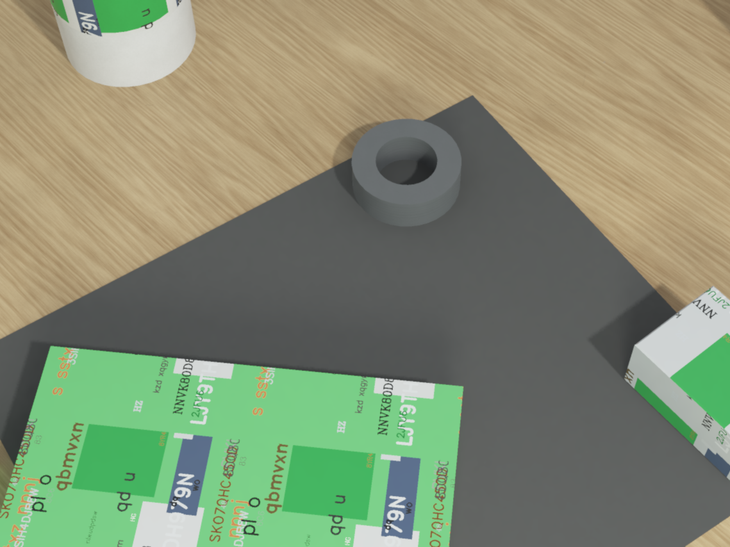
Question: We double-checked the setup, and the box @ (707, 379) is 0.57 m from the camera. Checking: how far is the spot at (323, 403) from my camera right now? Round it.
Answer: Measured from the camera, the spot at (323, 403) is 0.57 m away.

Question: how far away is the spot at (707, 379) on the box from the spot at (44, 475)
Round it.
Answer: The vector from the spot at (707, 379) on the box to the spot at (44, 475) has a length of 0.3 m.

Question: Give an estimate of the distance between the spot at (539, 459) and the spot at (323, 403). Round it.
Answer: Going straight from the spot at (539, 459) to the spot at (323, 403) covers 0.1 m.

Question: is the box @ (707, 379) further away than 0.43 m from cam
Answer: yep

